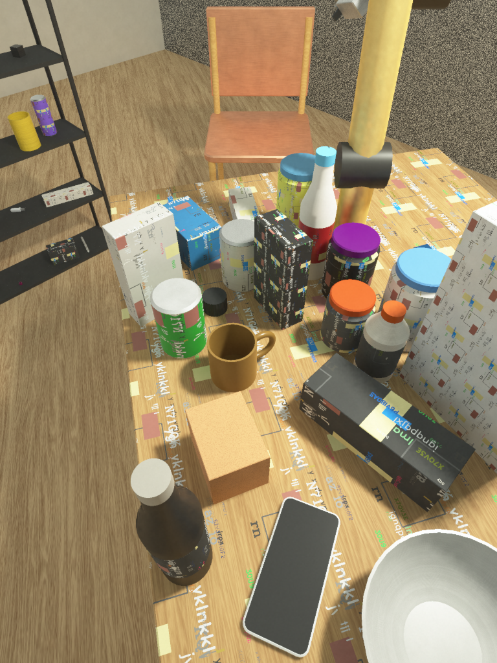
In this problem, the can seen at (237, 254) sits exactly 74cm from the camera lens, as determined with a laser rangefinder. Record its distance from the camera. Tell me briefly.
Depth: 74cm.
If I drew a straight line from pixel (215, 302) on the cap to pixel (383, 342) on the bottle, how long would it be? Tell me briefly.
It comes to 29.6cm.
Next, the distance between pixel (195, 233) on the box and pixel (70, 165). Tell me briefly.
228.9cm
